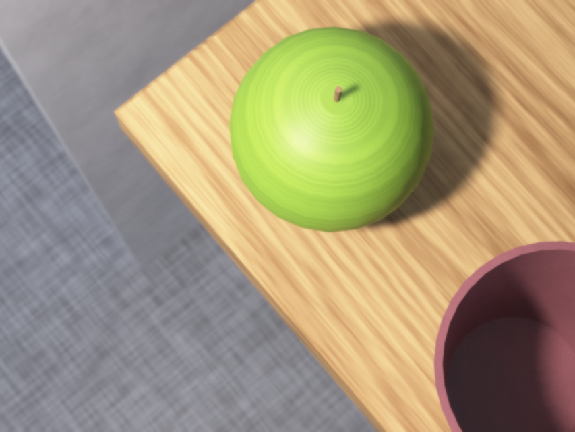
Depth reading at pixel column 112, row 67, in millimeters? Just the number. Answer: 743
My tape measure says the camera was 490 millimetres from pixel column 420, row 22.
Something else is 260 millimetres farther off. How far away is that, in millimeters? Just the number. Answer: 750
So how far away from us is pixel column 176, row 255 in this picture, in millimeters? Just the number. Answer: 1299
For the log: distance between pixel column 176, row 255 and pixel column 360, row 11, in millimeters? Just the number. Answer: 836
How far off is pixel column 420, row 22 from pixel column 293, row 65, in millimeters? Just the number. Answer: 104
